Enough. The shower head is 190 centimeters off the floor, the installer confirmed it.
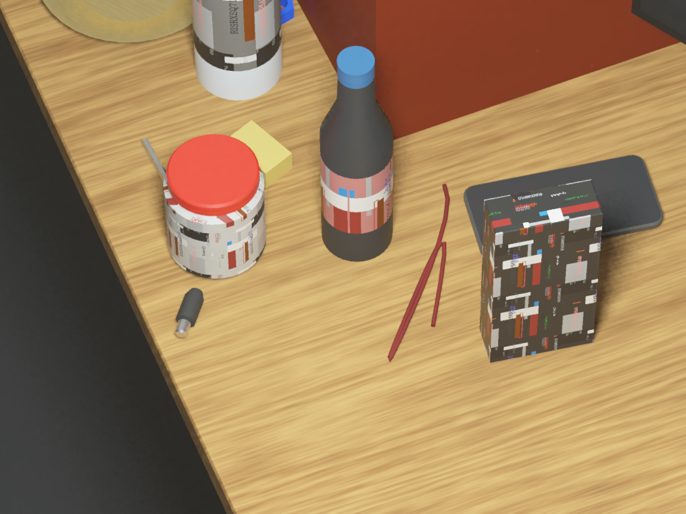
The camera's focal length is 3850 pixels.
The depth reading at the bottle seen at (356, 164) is 311 centimeters.
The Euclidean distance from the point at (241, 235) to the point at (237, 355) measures 10 centimeters.
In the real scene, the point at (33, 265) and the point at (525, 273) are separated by 109 centimeters, point to point.
